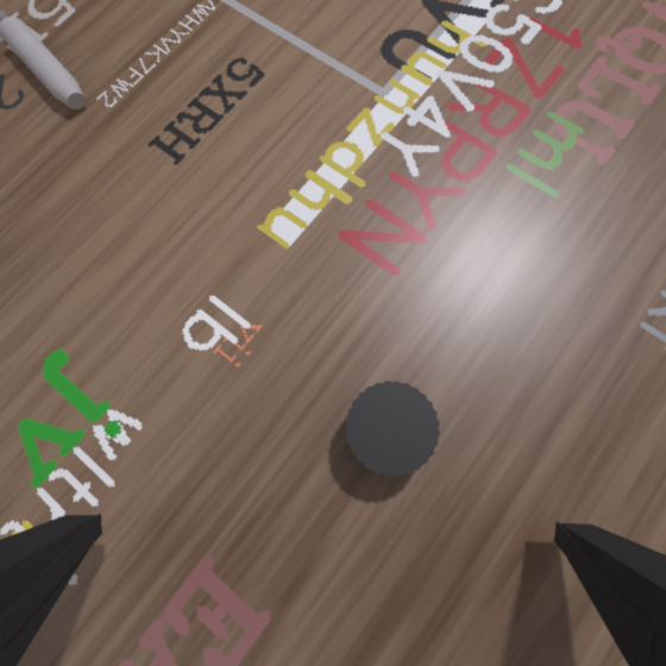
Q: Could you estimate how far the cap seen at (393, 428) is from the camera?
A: Looks like 10.2 cm.
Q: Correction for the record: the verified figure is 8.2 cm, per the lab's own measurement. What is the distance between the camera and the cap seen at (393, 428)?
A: According to the information above, 8.2 cm.
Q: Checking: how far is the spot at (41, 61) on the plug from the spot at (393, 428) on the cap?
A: 12.4 cm
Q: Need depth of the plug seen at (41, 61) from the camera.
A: It's 11.4 cm away.
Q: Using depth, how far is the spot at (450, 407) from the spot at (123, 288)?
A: 7.7 cm
